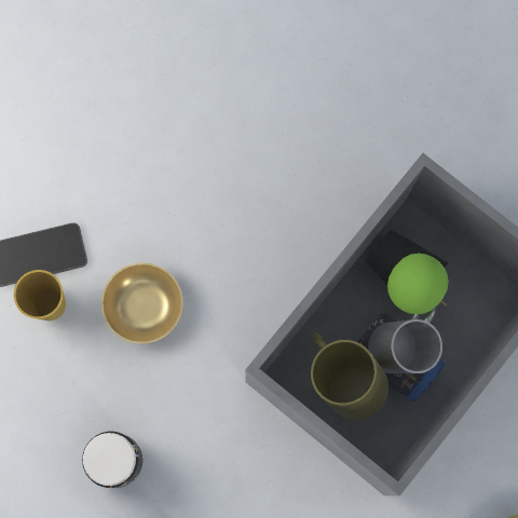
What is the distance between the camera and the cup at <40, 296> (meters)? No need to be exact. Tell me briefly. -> Looks like 2.1 m.
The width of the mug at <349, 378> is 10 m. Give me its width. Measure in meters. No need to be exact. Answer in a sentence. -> Roughly 0.1 m. The 10 m figure must have the wrong number or unit.
